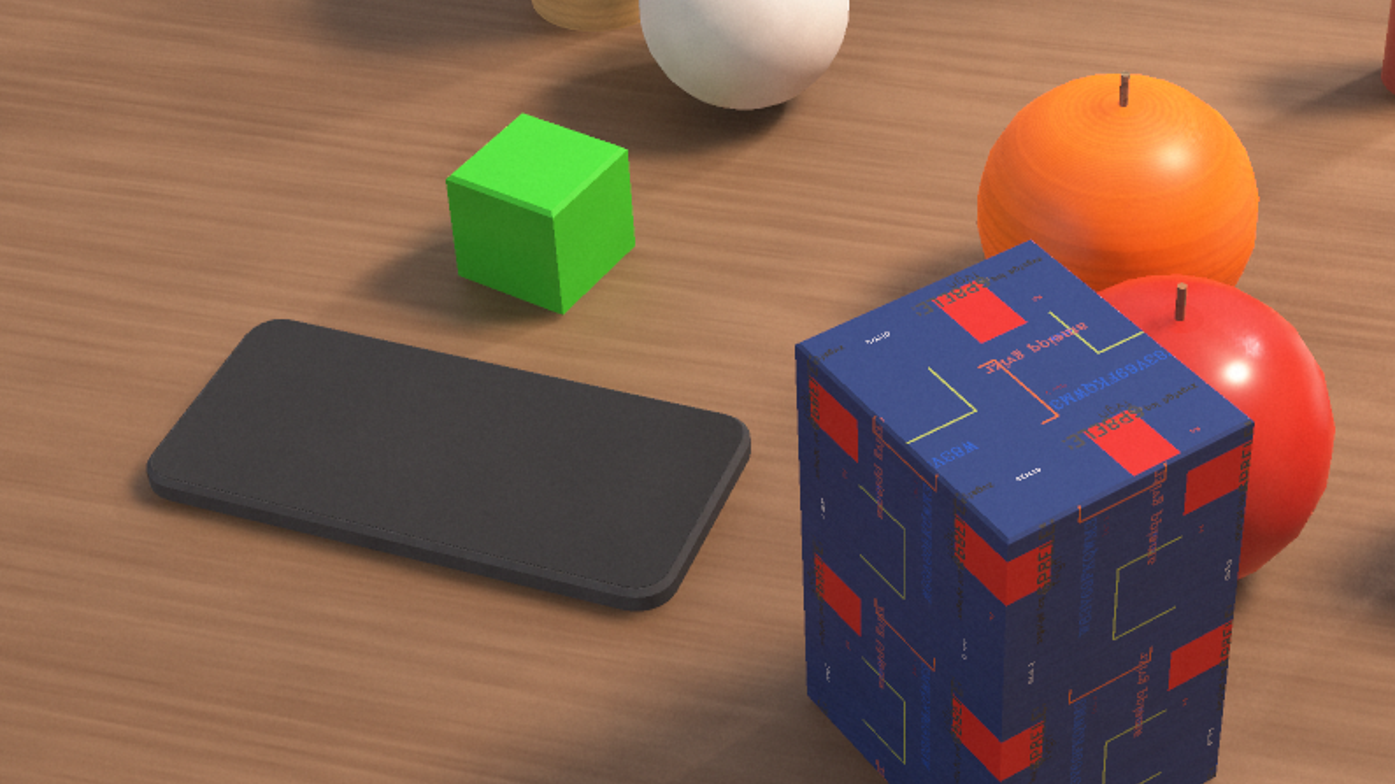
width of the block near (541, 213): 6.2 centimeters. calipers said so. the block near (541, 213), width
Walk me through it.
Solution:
Real size = 6.2 cm (given)
No estimate is needed, so the answer is 6.2 cm.
